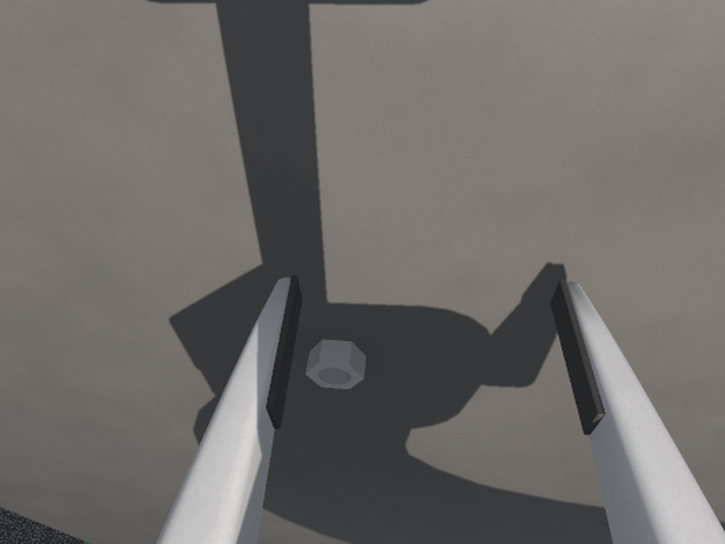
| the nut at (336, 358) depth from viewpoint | 7.1 inches |
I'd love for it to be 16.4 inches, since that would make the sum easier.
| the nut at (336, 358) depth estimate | 7.1 inches |
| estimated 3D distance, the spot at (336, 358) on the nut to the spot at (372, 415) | 2.6 inches |
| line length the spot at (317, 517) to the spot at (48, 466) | 7.5 inches |
